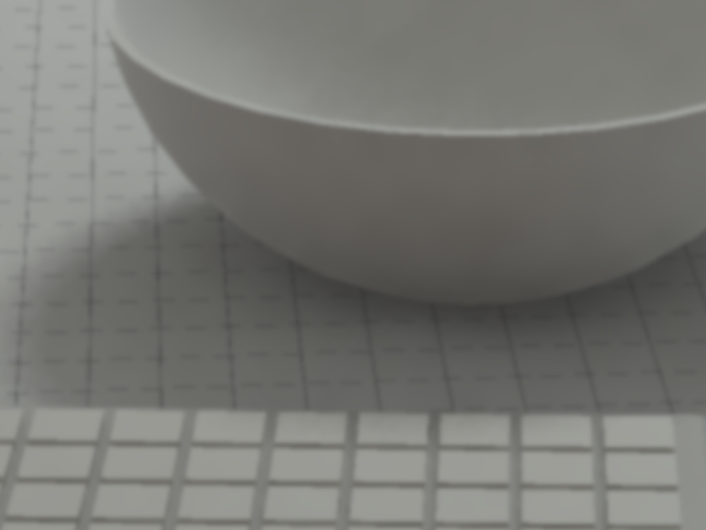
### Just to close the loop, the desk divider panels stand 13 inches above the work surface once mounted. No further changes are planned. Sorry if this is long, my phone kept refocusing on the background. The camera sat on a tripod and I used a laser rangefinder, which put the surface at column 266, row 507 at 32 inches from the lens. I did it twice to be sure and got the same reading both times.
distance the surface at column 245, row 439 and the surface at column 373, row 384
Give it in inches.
I get 2.9 inches.

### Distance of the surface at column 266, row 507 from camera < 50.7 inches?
yes

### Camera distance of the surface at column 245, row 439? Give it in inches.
33.2 inches.

